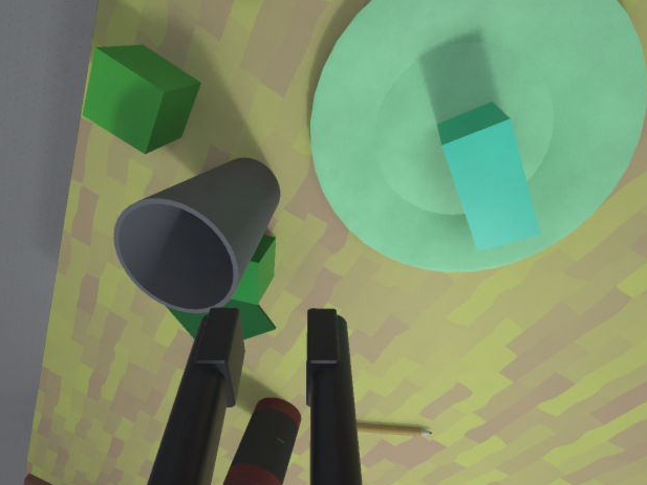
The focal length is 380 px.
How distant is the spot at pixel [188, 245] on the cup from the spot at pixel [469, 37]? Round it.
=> 23 cm
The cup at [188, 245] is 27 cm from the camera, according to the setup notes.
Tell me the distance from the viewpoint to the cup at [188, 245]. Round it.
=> 27 cm
